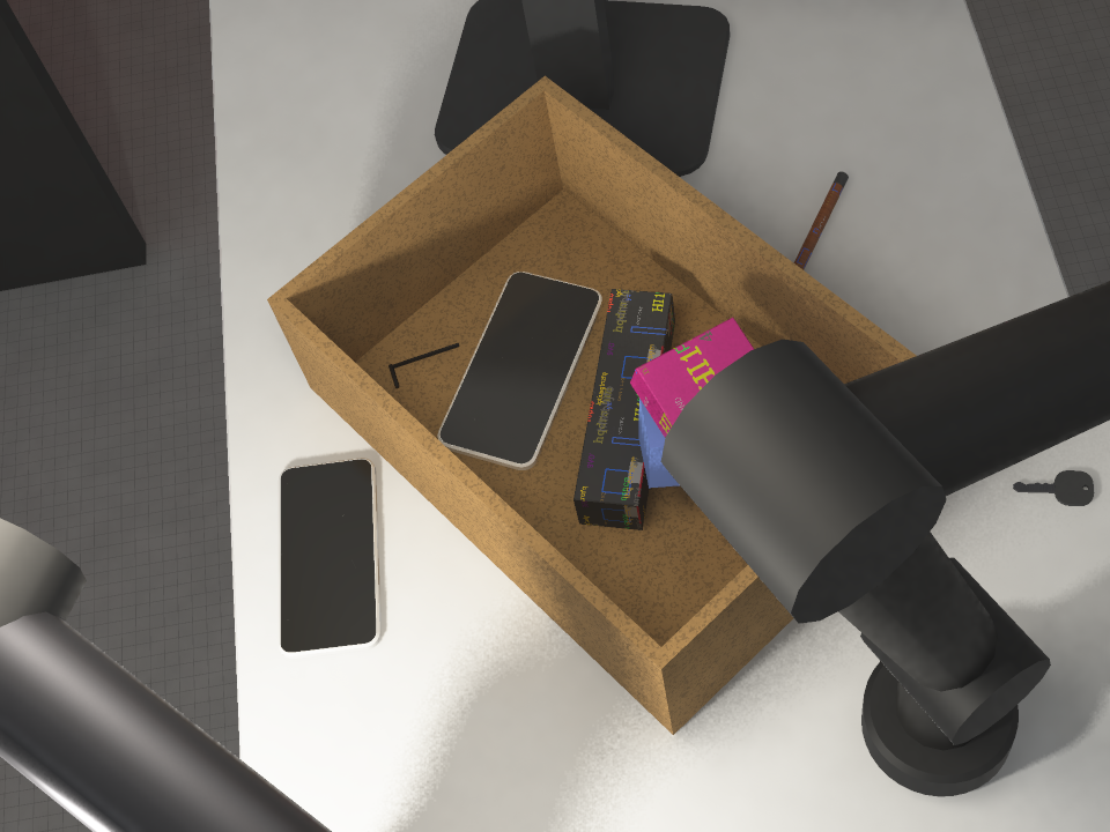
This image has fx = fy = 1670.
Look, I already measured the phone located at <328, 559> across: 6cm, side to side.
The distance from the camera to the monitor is 113.6cm.
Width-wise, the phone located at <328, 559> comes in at 6cm.
